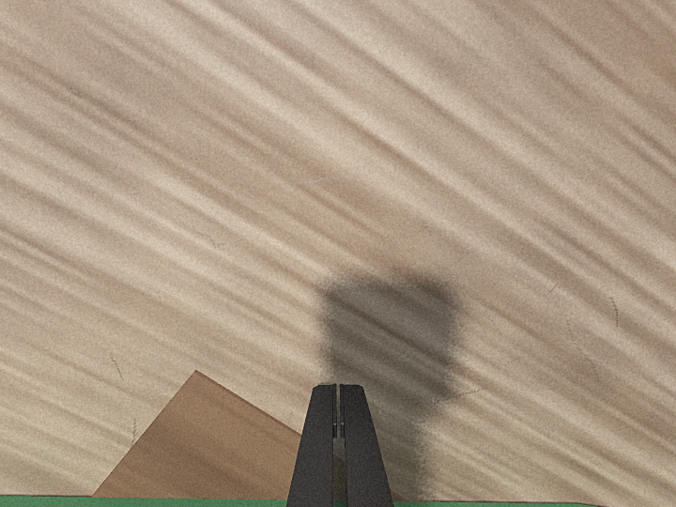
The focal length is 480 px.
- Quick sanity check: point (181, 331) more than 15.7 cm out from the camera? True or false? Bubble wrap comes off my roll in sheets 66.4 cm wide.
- false
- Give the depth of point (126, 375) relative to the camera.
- roughly 12.5 cm
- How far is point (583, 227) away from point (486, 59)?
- roughly 4.6 cm
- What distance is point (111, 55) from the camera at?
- roughly 9.8 cm
